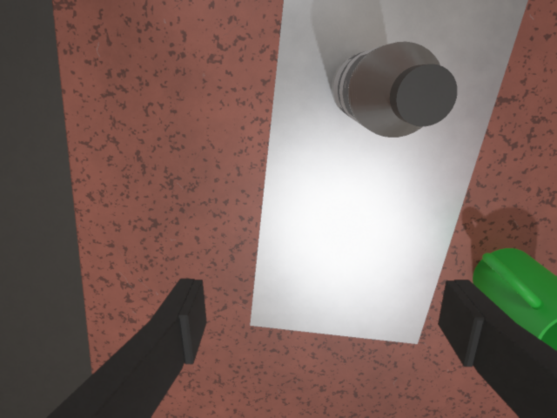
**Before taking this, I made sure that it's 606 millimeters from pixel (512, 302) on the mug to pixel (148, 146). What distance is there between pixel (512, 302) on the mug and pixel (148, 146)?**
606 millimeters.

